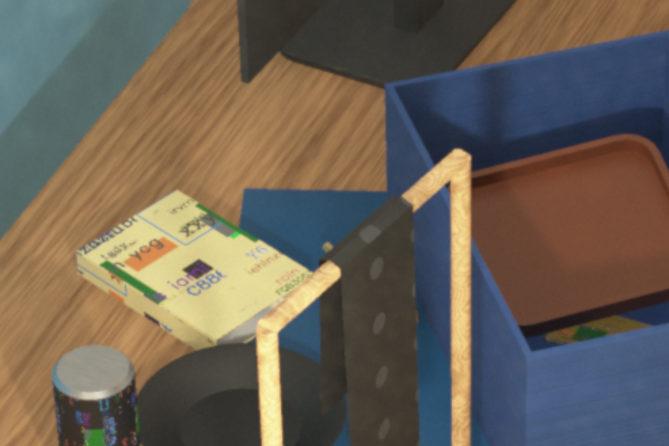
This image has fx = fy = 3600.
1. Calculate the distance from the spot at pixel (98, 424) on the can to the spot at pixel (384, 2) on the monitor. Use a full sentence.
The direct distance between the spot at pixel (98, 424) on the can and the spot at pixel (384, 2) on the monitor works out to 0.74 metres.
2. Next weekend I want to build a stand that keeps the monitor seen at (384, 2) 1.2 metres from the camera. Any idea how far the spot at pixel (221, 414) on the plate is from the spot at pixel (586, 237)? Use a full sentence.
Measured point to point, the spot at pixel (221, 414) on the plate and the spot at pixel (586, 237) are 0.34 metres apart.
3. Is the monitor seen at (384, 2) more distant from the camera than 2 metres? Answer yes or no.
yes
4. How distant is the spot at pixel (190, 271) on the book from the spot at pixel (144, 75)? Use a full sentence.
A straight line from the spot at pixel (190, 271) on the book to the spot at pixel (144, 75) would be 0.34 metres long.
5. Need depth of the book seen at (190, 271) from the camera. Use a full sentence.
The book seen at (190, 271) has a depth from the camera of 3.12 metres.
